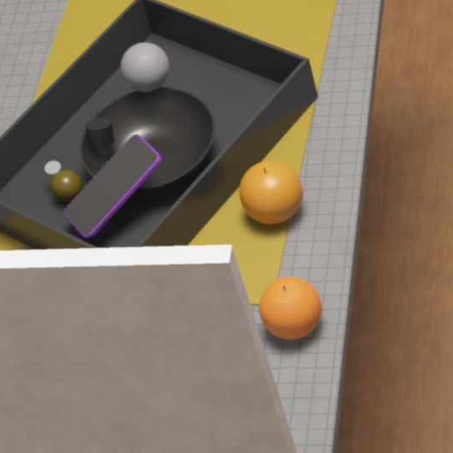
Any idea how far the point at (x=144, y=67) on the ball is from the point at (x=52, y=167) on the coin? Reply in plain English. roughly 18 centimetres
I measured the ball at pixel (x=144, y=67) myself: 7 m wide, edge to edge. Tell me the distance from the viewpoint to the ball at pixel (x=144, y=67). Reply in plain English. I'd say 249 centimetres.
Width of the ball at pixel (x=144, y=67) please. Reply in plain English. About 7 centimetres, going by the photo. Is 7 m a typo?
